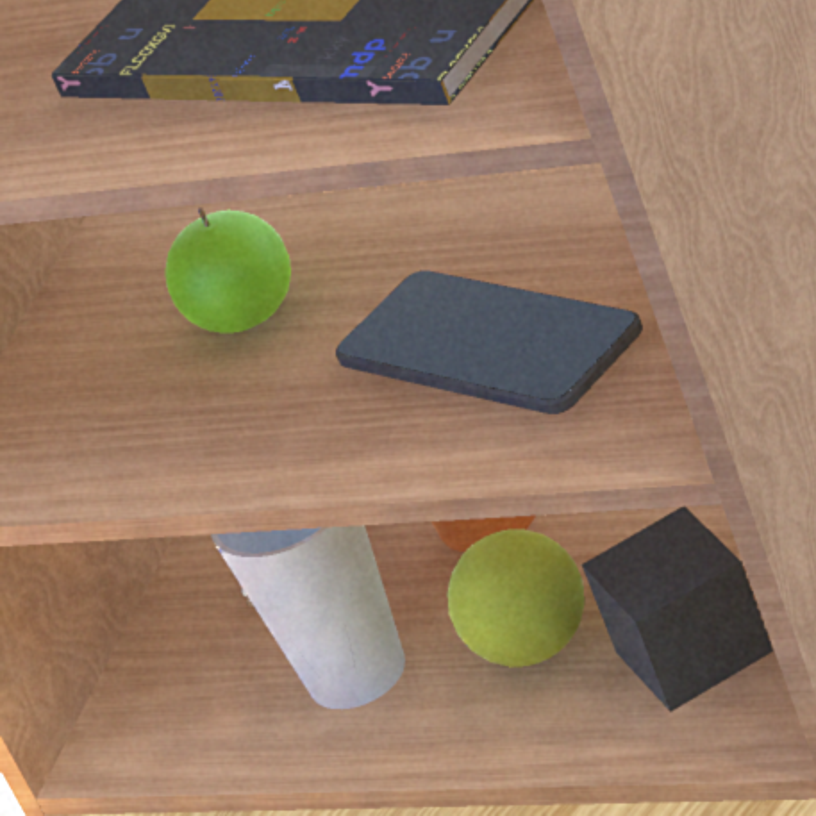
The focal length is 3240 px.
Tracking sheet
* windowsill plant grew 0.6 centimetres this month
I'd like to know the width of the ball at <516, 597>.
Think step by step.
Distance: about 156.0 cm
Edge pixels: (467, 646), (563, 550)
Size in pixels = sqrt((563 - 467)^2 + (646 - 550)^2) = 136 px
Actual size = distance * size in pixels / focal length = 156.0 * 136 / 3240 = 6.5 cm
